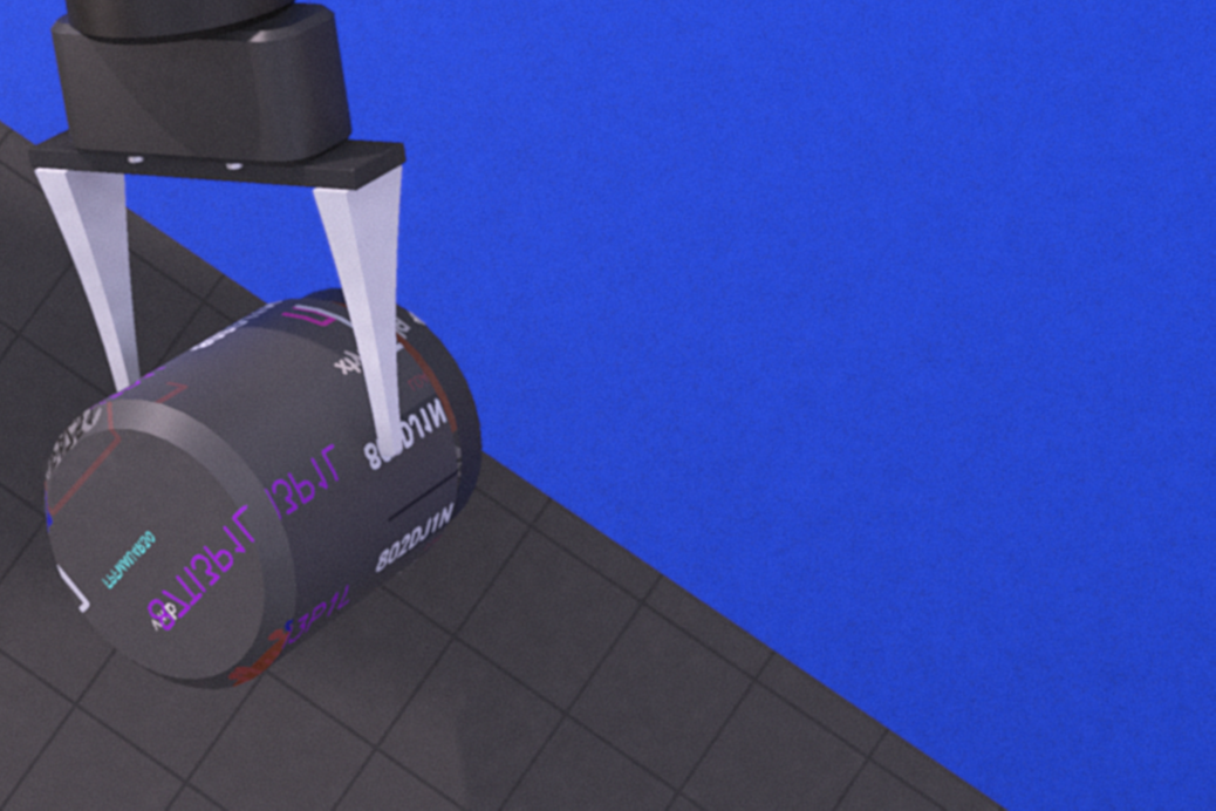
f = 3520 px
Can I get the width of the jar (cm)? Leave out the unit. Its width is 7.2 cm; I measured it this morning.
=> 7.2
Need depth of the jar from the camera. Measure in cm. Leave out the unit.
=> 80.2
